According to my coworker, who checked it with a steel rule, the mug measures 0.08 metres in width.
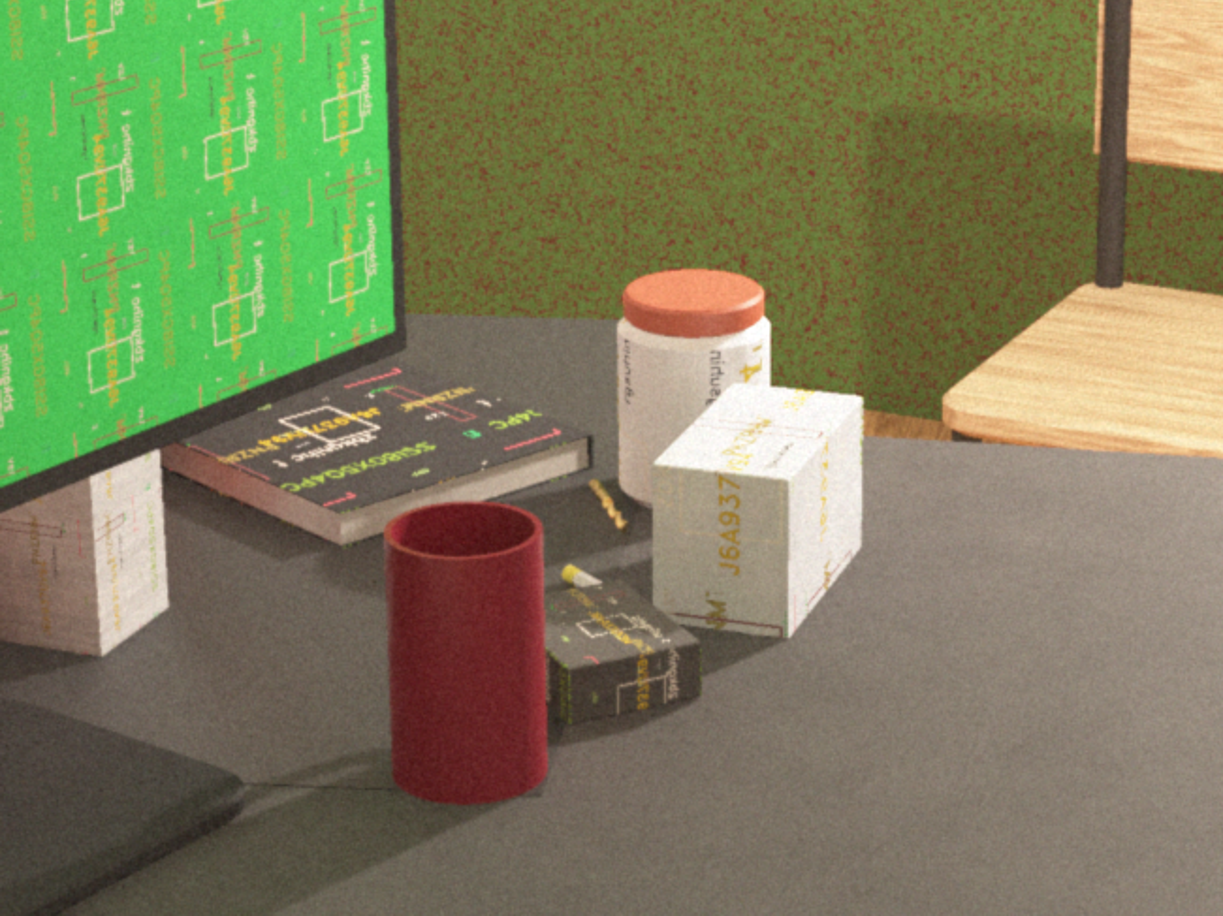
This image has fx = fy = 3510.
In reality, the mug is 0.08 metres wide.
